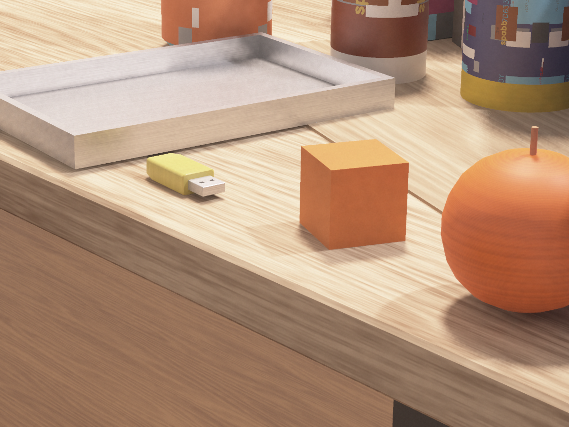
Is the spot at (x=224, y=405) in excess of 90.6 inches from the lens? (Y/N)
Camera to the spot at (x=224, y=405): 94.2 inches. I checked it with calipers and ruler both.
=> Y.
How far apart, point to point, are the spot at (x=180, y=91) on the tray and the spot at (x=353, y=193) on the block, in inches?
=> 10.3 inches.
